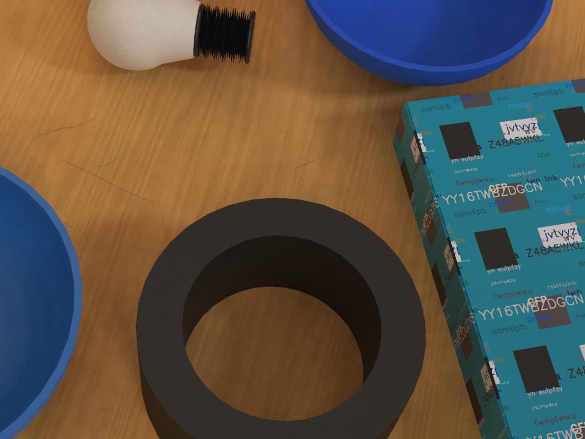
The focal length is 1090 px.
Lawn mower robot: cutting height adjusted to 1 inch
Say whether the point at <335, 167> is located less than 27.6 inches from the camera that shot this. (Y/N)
Y.
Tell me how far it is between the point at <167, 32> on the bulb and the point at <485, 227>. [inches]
6.6
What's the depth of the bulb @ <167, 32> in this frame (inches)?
19.4
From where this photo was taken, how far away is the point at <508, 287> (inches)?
17.6
